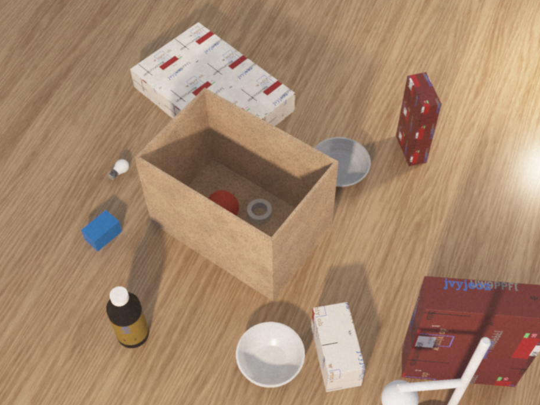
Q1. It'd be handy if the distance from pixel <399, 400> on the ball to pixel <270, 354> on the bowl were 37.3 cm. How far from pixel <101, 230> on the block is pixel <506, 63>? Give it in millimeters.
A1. 983mm

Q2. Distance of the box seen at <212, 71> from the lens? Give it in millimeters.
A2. 1728mm

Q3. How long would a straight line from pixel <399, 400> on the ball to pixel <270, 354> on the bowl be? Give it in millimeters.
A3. 361mm

